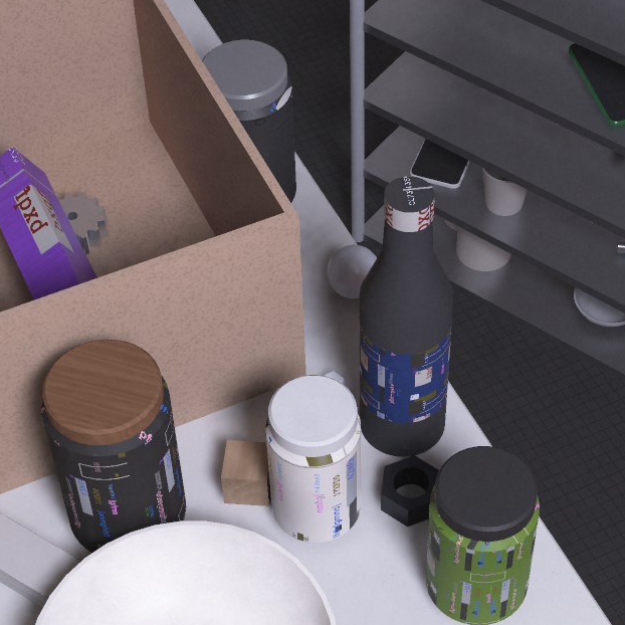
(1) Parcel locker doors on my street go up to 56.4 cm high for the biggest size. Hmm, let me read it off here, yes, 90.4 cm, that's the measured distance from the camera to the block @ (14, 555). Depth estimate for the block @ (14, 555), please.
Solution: 90.4 cm.
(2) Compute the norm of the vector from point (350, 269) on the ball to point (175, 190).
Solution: 15.4 cm.
